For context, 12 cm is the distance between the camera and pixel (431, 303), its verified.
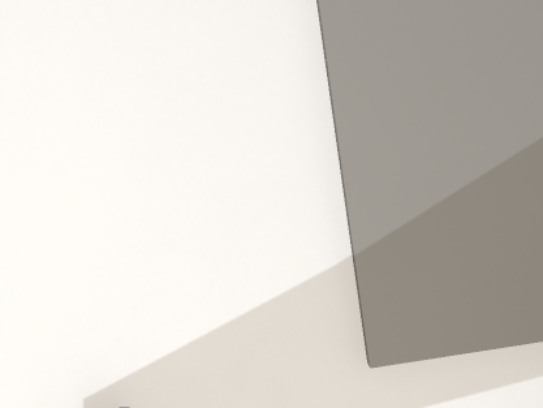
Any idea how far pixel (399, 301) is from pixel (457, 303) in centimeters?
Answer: About 0.9 centimeters.
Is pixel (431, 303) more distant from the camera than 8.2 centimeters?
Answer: Yep.
